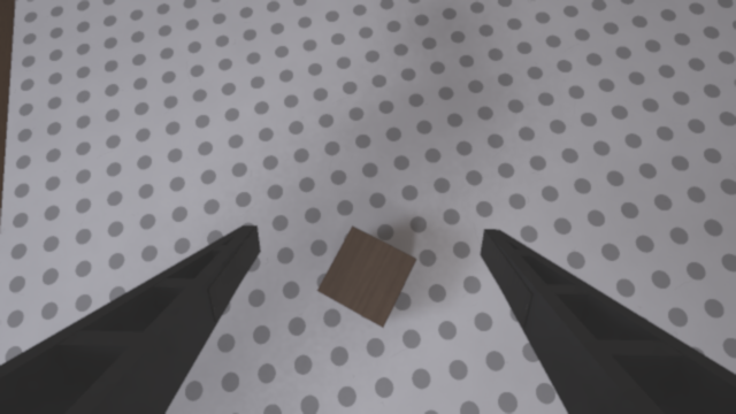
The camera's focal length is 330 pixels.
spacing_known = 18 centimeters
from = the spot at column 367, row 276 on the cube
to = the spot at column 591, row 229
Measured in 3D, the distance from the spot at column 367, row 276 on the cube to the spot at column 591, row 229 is 18 centimeters.
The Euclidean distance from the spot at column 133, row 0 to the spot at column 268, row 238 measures 29 centimeters.
